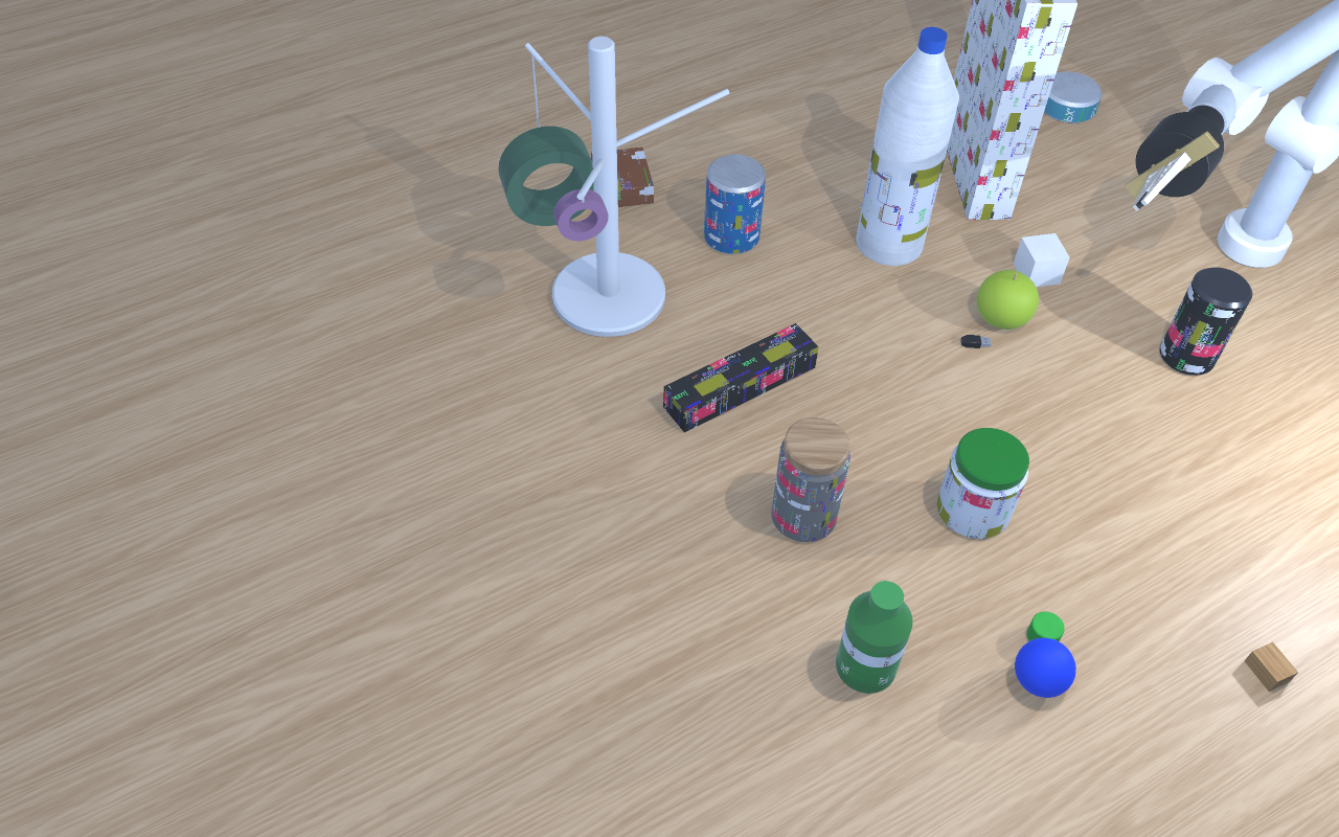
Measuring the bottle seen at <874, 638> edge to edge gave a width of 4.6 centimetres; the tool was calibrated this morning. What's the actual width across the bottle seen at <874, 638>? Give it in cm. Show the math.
Real span = 4.6 cm (from the question)
So the width is 4.6 cm.
